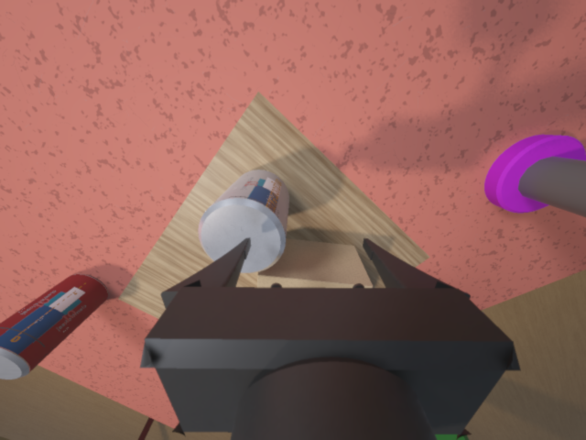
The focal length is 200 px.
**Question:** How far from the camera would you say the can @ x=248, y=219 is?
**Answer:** 6.3in

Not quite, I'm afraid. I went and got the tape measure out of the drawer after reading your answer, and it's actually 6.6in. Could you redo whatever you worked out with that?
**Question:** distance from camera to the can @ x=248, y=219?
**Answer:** 6.6in

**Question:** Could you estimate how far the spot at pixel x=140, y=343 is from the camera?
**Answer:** 16.8in

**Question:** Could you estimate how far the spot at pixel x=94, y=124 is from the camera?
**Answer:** 9.6in

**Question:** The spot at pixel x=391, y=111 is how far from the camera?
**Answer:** 9.2in

